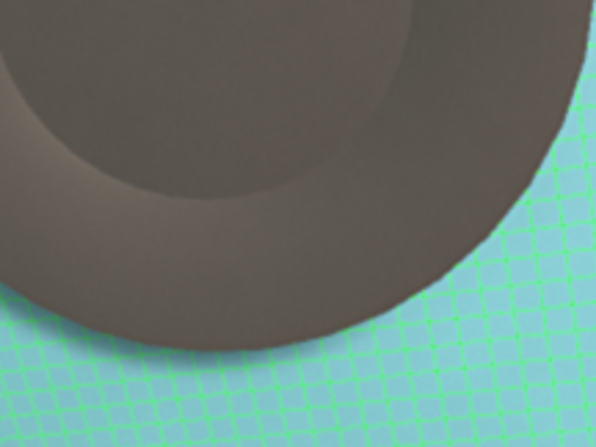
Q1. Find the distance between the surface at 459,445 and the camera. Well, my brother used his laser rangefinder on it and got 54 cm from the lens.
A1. The surface at 459,445 sits 54 cm from the camera.

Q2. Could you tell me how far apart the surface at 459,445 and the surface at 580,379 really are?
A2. The segment joining the surface at 459,445 and the surface at 580,379 has a length of 6.1 cm.

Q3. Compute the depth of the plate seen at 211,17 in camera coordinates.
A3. The distance between the lens and the plate seen at 211,17 is 47.9 cm.

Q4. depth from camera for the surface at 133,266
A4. In camera coordinates, the surface at 133,266 has a depth of 51.1 cm.

